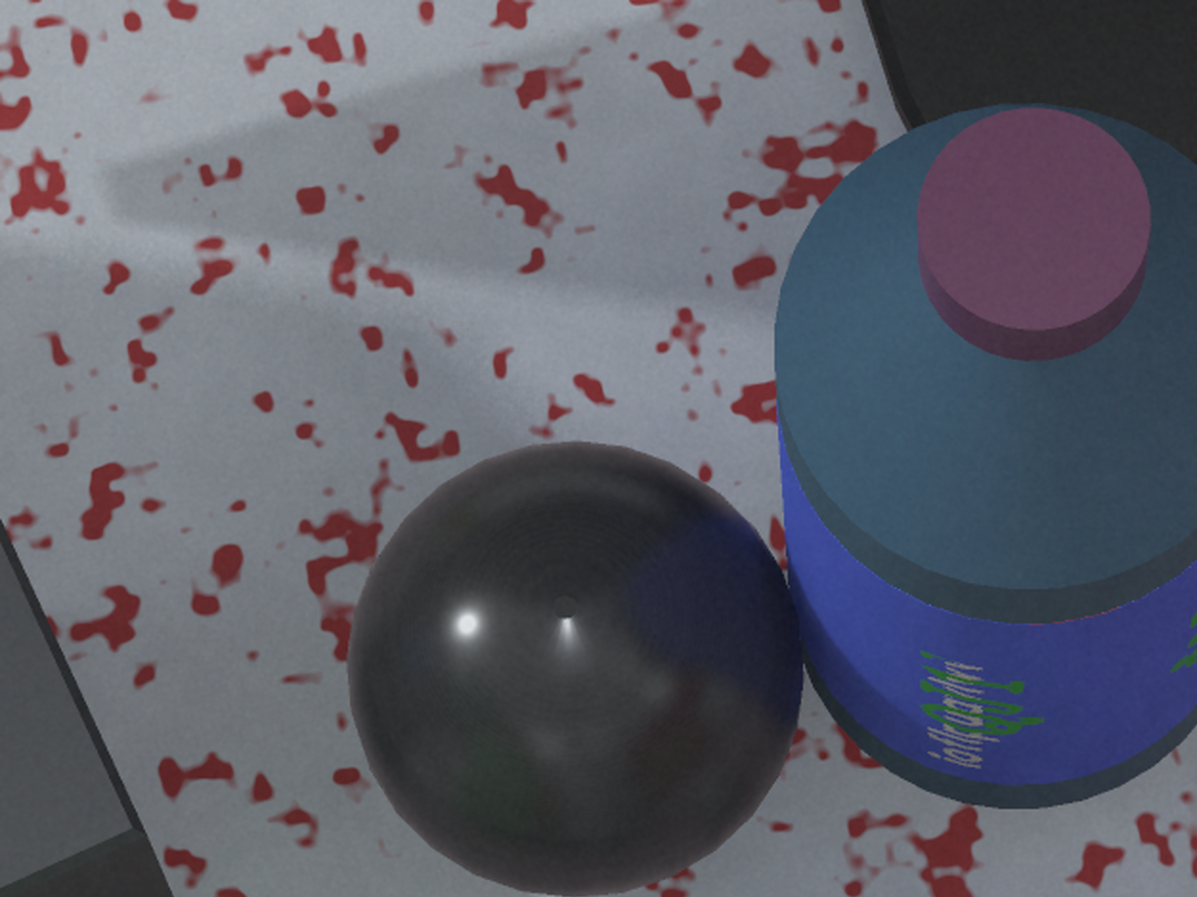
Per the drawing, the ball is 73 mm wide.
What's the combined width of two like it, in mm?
146 mm.

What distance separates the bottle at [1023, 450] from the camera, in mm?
1072 mm.

